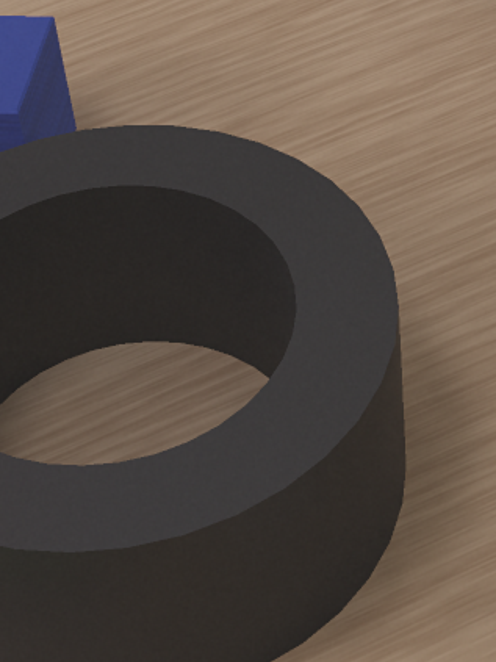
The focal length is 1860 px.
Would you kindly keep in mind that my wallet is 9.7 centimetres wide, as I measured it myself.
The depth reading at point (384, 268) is 37 centimetres.
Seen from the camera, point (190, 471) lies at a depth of 33 centimetres.
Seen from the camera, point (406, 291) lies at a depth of 43 centimetres.
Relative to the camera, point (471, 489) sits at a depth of 39 centimetres.
